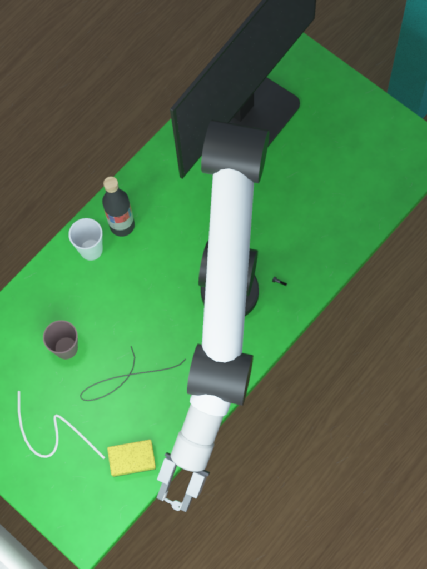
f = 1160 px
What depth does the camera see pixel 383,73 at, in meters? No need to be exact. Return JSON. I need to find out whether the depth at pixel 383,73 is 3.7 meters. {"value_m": 3.6}
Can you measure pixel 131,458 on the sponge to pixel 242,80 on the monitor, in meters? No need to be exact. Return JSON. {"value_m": 0.9}
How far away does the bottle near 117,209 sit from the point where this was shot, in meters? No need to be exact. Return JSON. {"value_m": 2.6}
